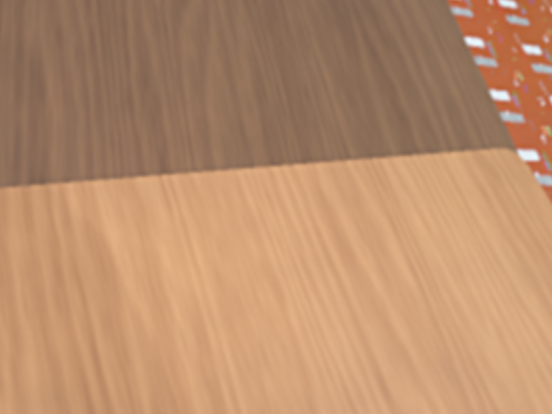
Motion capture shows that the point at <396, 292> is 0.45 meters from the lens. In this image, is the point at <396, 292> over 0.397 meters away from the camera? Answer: Yes
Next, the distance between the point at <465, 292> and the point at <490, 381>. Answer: 0.067 meters
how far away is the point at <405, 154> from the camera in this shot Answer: 0.536 meters
